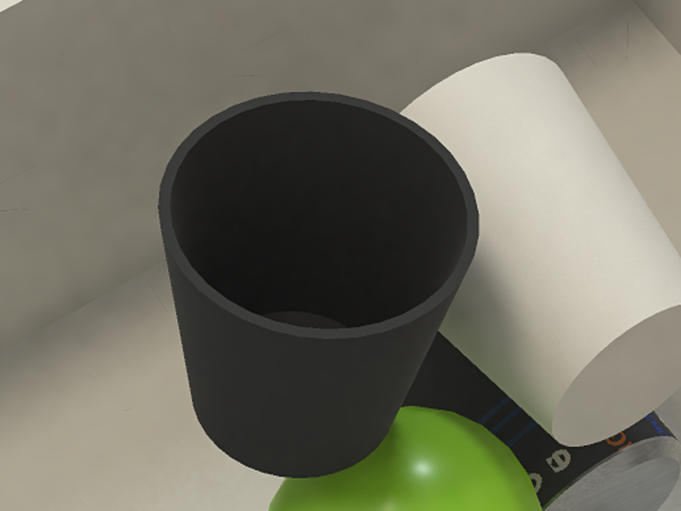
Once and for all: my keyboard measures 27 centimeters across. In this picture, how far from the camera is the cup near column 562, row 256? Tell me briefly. Roughly 70.2 centimeters.
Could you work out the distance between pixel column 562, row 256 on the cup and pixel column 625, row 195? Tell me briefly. Roughly 3.2 centimeters in a straight line.
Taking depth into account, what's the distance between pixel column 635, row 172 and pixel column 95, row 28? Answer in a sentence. It's about 22.1 centimeters.
